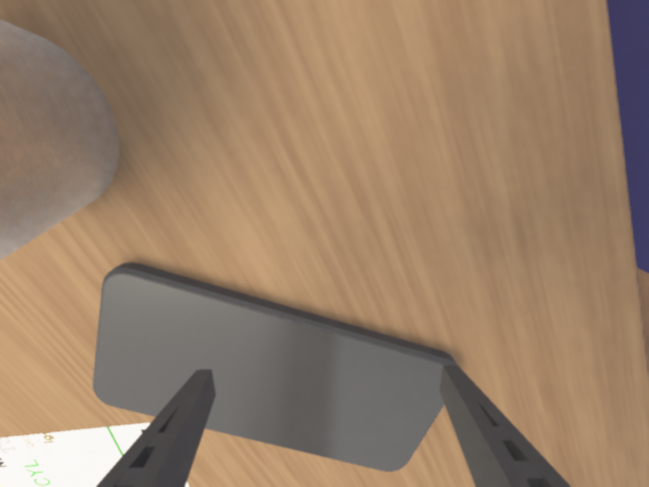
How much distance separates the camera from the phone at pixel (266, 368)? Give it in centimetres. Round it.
Estimated at 14 centimeters.

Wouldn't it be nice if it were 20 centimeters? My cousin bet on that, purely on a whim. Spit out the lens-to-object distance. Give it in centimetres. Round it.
The camera is 14 centimeters from the phone at pixel (266, 368).

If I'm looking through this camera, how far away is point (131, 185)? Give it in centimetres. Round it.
Roughly 12 centimeters from the viewpoint.

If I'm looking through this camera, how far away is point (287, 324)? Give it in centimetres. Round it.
Approximately 13 centimeters.

